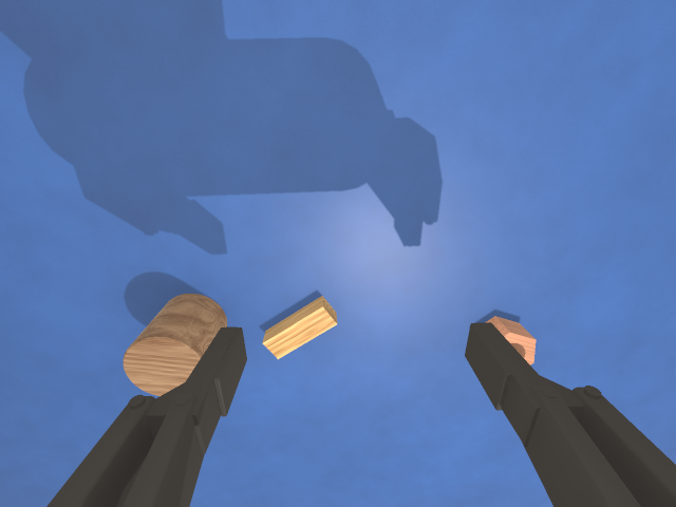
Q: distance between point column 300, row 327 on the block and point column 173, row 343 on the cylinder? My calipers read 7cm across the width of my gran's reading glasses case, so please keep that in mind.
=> 7.8cm
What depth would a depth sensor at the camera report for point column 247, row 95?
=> 16.8cm
